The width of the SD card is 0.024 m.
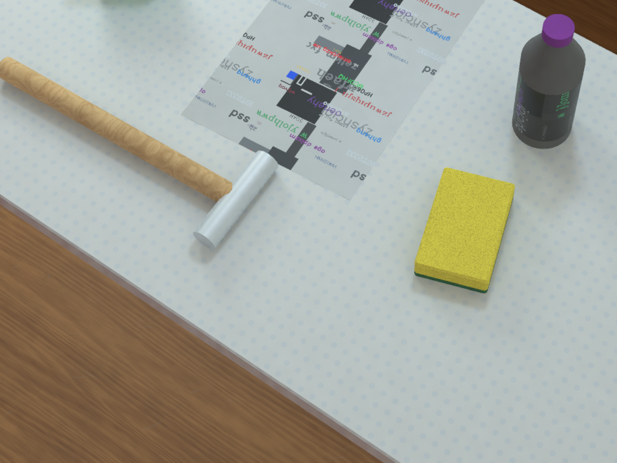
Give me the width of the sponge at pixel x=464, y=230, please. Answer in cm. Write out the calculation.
Depth ≈ 123.1 cm
Opposite edges: (427, 219), (501, 240)
Size in pixels = √((501 − 427)² + (240 − 219)²) = 77 px
Focal length ≈ 1250 px
Physical size = depth × size in pixels / focal length = 123.1 × 77 / 1250 = 7.6 cm
